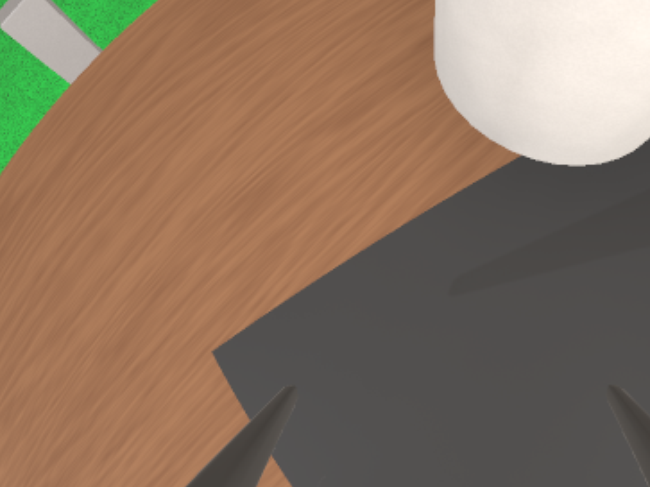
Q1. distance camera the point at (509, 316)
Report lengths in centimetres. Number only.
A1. 12.3

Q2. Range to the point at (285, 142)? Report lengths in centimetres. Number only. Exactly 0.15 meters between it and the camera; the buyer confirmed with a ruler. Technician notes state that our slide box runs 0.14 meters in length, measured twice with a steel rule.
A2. 15

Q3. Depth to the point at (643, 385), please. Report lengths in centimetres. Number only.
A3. 10.6

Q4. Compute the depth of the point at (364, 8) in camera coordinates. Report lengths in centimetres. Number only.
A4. 15.7

